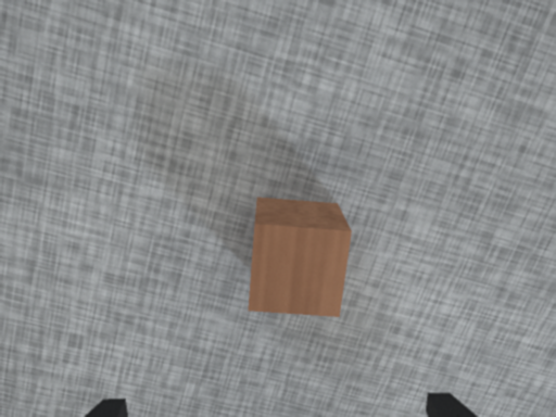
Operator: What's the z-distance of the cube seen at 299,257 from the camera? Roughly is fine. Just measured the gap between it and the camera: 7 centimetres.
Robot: 7 centimetres
